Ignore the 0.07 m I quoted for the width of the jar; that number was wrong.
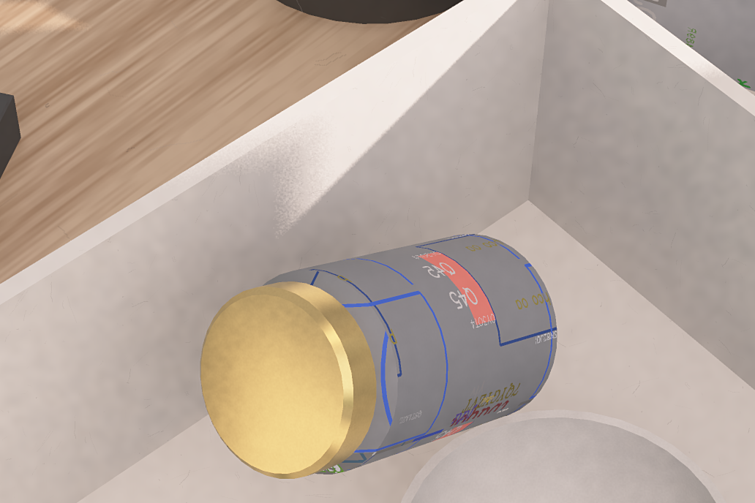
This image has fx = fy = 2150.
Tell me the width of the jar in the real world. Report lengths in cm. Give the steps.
Distance from the camera ≈ 63.2 cm
Edge pixels: (354, 257), (403, 451)
Apparent size = √((403 - 354)² + (451 - 257)²) = 200 px
Real size = distance from the camera × apparent size / focal length = 63.2 × 200 / 2150 = 5.9 cm
